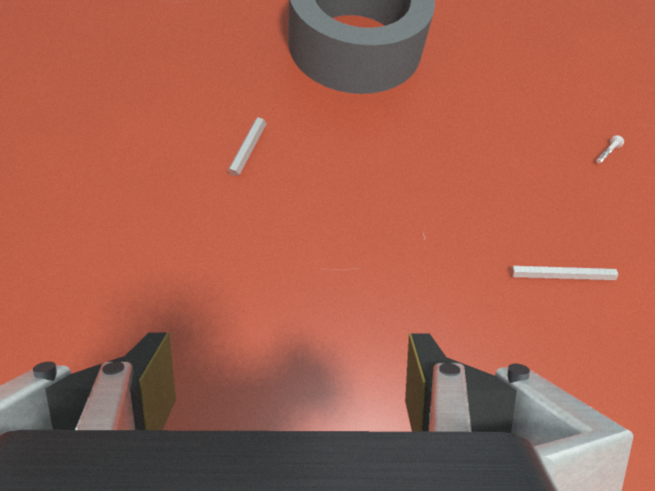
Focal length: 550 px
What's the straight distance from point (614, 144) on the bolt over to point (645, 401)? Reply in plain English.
Around 19.7 cm.
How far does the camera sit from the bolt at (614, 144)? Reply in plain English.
It's roughly 42.1 cm from the lens.
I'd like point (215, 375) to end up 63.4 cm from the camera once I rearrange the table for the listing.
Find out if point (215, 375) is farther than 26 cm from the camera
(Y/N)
Y
